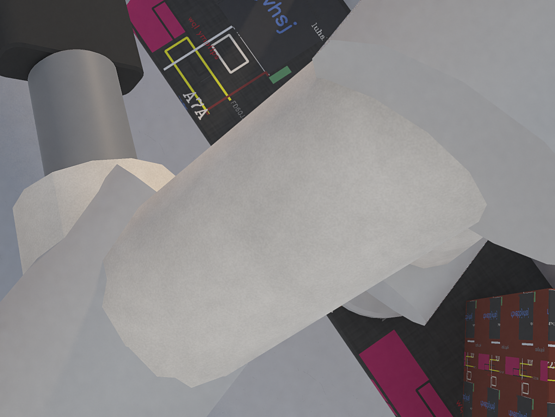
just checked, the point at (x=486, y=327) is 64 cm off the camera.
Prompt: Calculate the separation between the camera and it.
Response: 64 cm

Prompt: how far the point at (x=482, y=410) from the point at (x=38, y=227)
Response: 45.9 cm

